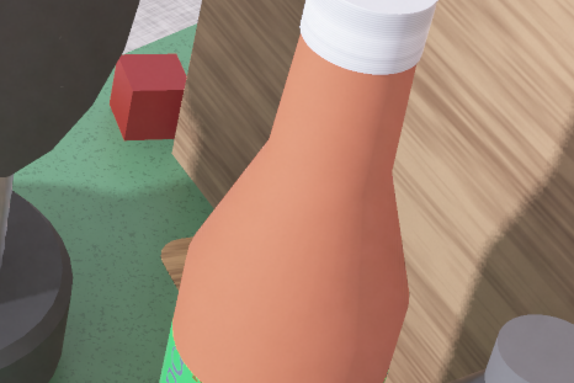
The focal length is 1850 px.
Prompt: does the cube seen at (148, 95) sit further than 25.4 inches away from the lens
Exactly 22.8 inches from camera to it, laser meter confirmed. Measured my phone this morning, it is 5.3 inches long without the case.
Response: no

